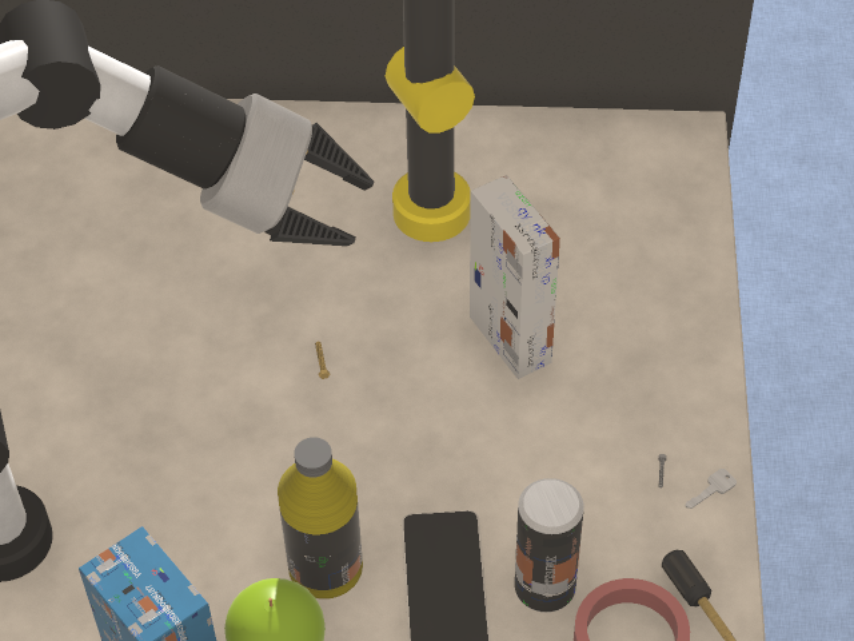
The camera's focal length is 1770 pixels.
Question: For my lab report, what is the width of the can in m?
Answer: Approx. 0.05 m.

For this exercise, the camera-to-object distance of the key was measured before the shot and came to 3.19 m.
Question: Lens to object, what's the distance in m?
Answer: 3.19 m.

